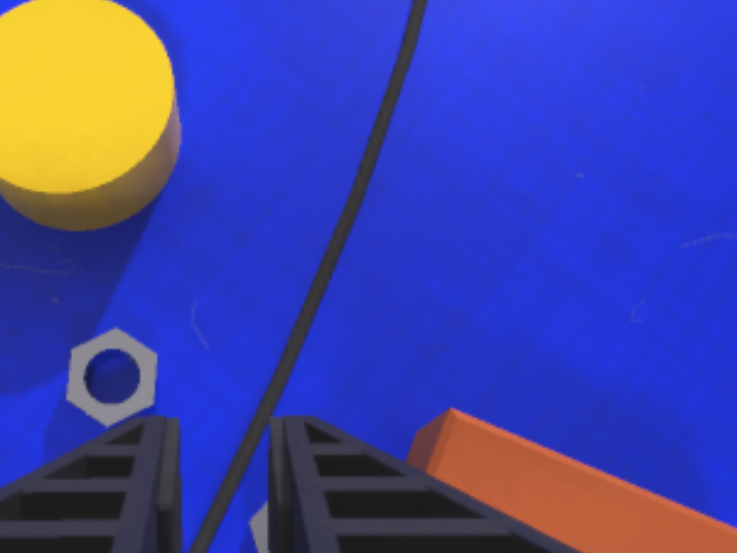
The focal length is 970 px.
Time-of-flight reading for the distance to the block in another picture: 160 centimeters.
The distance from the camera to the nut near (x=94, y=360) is 17.6 centimeters.
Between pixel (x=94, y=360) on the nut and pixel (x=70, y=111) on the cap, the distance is 4.7 centimeters.
